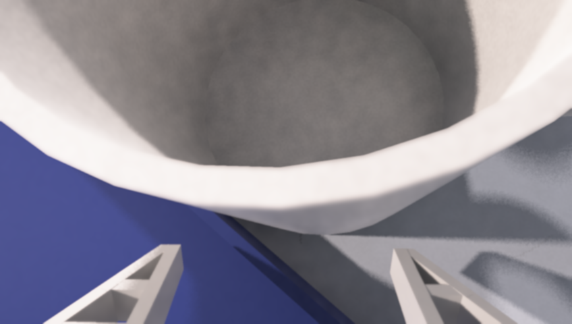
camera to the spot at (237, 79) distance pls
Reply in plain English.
Depth: 12.5 cm.

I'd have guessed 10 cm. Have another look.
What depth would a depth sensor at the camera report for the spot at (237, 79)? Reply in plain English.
Around 12.5 cm.

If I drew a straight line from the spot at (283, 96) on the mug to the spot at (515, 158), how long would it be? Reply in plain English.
Just about 7 cm.

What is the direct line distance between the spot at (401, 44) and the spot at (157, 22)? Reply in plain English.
approx 7.2 cm

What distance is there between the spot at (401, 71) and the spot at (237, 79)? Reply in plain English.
Somewhere around 5.1 cm.

